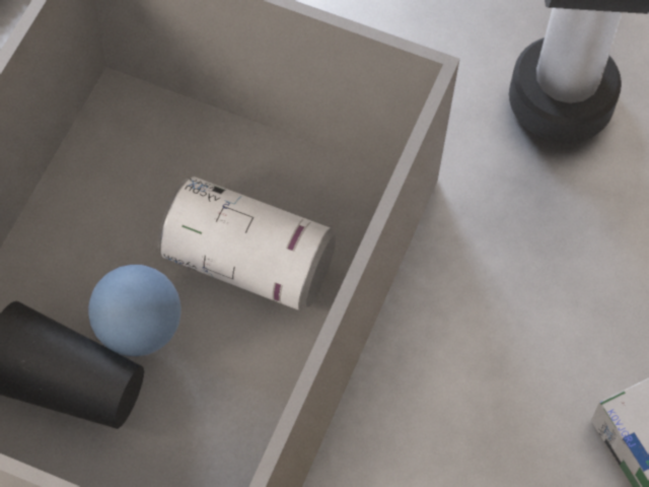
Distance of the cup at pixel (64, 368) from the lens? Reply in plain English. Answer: The camera sees the cup at pixel (64, 368) at a depth of 112 centimeters.
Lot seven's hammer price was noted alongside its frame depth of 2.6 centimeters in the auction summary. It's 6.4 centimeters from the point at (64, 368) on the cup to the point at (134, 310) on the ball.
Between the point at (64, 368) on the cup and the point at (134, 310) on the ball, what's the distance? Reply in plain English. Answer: The Euclidean distance from the point at (64, 368) on the cup to the point at (134, 310) on the ball measures 6.4 centimeters.
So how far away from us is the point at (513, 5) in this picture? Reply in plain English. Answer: The distance between the lens and the point at (513, 5) is 137.2 centimeters.
